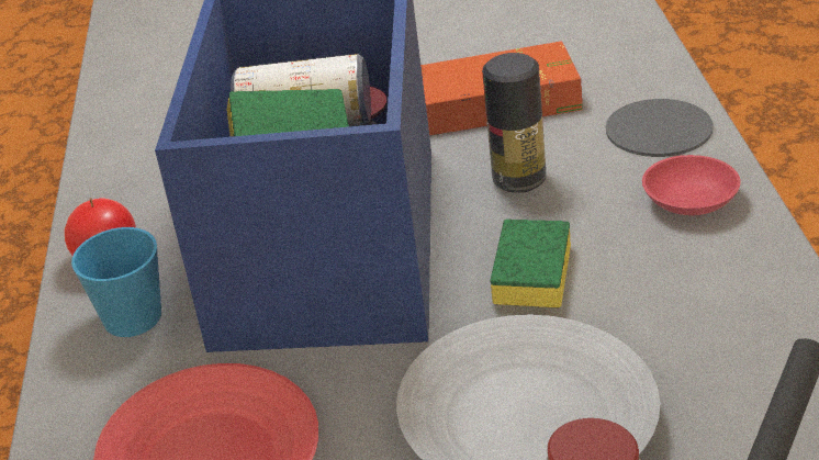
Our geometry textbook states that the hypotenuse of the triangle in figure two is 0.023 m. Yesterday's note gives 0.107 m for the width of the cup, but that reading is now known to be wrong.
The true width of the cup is 0.069 m.
